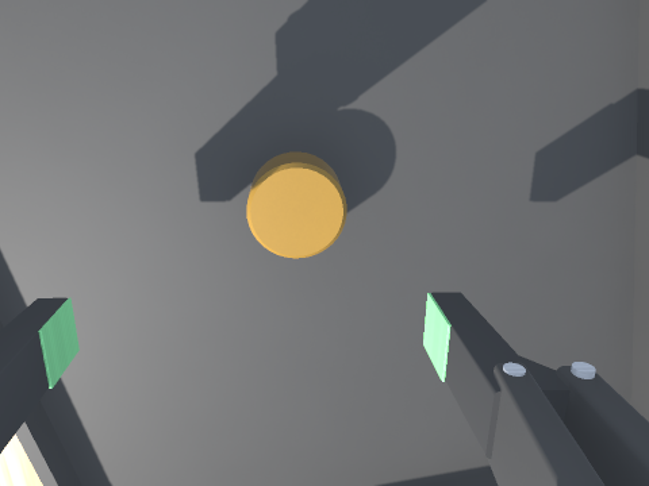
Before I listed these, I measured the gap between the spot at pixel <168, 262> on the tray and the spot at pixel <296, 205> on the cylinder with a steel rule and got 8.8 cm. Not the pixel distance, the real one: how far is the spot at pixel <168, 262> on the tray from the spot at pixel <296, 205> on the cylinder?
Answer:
It's 8.8 cm, as stated.
